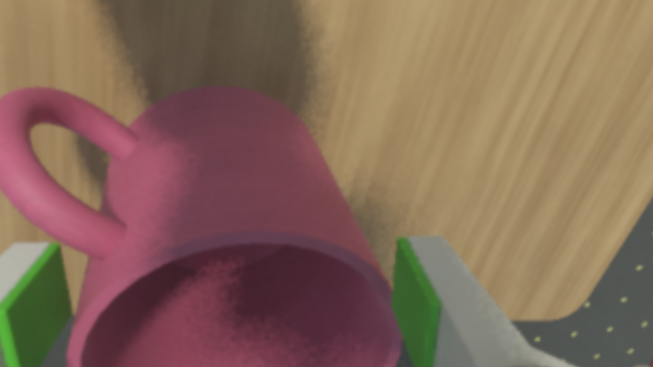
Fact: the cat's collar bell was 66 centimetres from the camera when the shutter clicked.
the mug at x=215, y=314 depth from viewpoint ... 18.8 centimetres
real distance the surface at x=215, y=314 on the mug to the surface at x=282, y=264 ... 3.3 centimetres
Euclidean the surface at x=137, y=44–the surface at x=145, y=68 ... 0.8 centimetres
